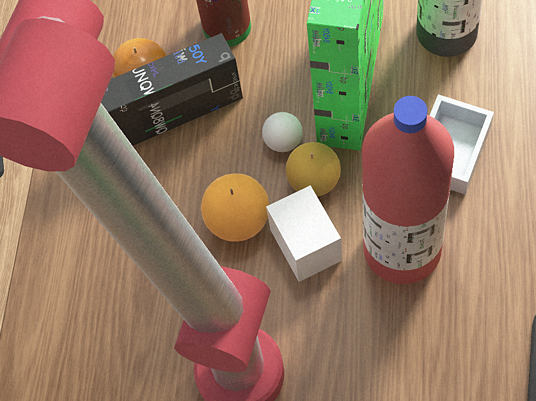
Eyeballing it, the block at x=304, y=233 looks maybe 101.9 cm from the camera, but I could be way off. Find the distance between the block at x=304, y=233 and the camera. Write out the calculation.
Physical size ≈ 9.1 cm
Endpoints: (285, 197), (324, 269)
Apparent size = √((324 − 285)² + (269 − 197)²) = 82 px
Focal length ≈ 1200 px
Distance from the camera = focal length × physical size / apparent size = 1200 × 9.1 / 82 = 133.2 cm
